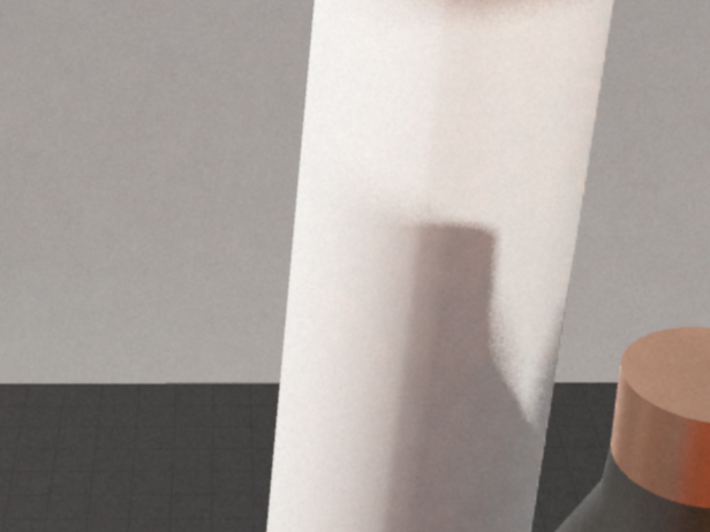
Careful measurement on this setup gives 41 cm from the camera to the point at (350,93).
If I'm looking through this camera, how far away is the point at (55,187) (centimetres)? 285 cm
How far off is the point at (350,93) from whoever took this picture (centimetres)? 41 cm
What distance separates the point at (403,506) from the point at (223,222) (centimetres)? 233 cm
